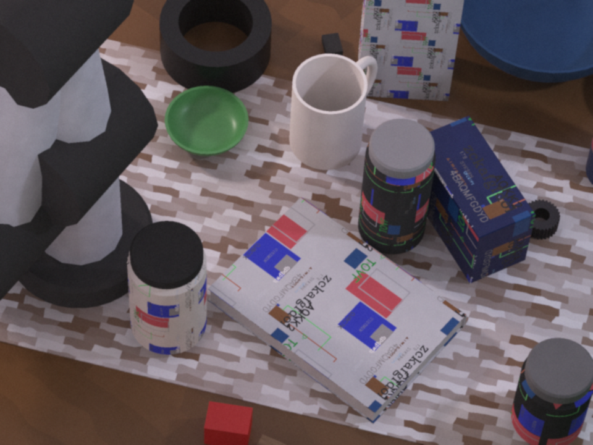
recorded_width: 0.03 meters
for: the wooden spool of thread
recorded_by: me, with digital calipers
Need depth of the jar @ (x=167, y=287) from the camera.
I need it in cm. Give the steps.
Physical size: about 7.1 cm
Endpoints: (128, 287), (206, 287)
Apparent size = 206 - 128 = 78 px
Focal length: about 2210 px
Distance from the camera = focal length * physical size / apparent size = 2210 * 7.1 / 78 = 201.2 cm
